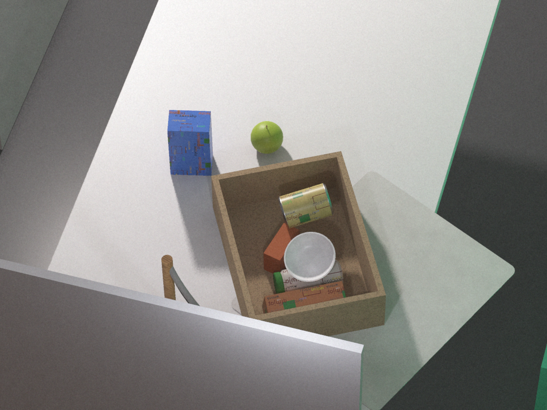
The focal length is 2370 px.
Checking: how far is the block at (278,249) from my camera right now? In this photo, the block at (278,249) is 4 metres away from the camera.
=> 4 metres
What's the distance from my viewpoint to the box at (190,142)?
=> 4.08 metres
